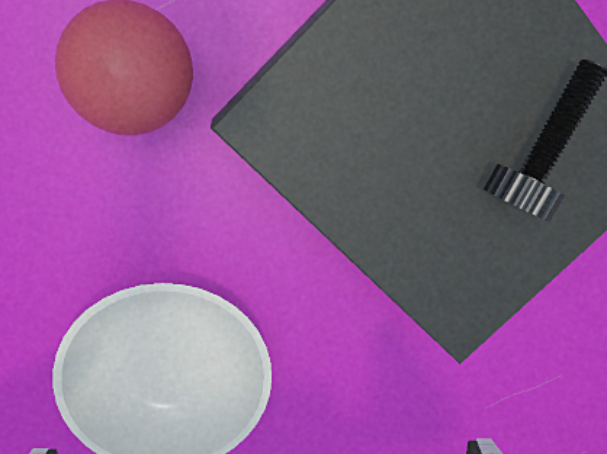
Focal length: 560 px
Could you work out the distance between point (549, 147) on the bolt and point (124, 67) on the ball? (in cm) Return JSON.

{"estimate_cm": 13.6}

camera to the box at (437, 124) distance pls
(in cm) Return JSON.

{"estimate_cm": 19.3}

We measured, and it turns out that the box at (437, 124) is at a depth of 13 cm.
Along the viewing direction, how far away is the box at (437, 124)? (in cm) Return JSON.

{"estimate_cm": 13}

